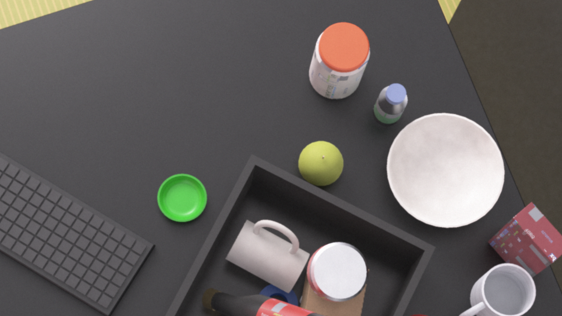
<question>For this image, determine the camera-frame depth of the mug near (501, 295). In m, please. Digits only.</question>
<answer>2.07</answer>
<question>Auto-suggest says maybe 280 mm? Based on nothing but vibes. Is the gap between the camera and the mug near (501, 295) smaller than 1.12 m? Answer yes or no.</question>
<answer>No.</answer>
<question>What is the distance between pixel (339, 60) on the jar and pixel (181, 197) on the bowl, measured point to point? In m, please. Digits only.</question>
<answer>0.32</answer>
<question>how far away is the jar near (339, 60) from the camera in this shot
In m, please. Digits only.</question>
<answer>2.01</answer>
